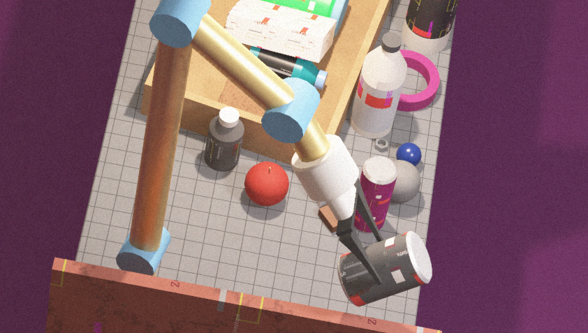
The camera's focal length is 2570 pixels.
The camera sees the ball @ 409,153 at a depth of 3.98 meters.
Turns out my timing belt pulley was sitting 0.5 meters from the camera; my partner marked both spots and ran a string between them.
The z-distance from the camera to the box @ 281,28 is 4 meters.
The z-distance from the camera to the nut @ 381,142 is 4.03 meters.
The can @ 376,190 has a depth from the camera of 3.83 meters.
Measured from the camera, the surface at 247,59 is 3.27 meters away.
